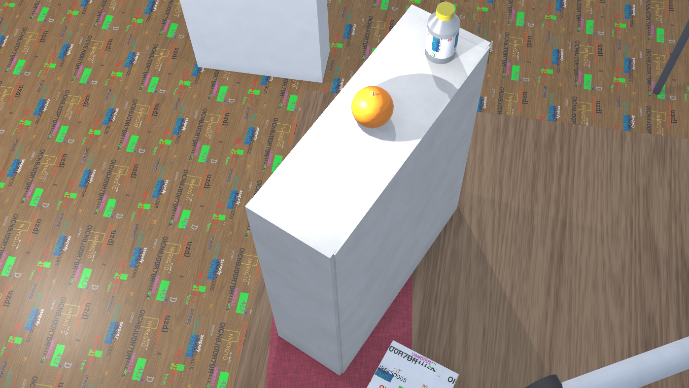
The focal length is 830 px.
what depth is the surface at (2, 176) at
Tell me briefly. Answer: About 297 cm.
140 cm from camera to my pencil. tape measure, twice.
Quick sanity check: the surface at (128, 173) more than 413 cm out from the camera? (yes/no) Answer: no
